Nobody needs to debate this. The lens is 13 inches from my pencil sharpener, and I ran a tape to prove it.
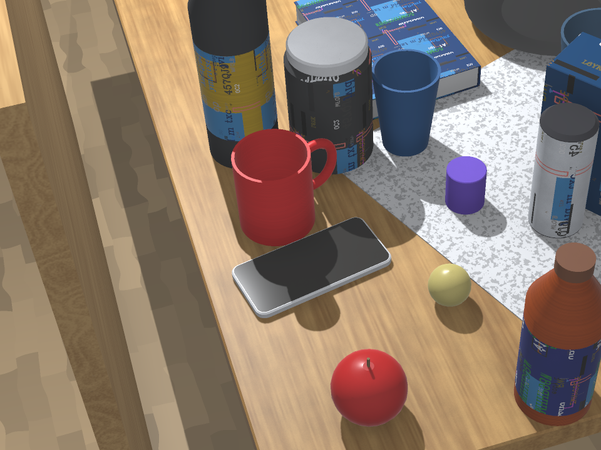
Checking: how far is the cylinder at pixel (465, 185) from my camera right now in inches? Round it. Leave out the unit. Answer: 44
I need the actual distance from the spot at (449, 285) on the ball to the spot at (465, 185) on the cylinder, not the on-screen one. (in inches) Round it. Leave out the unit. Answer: 5
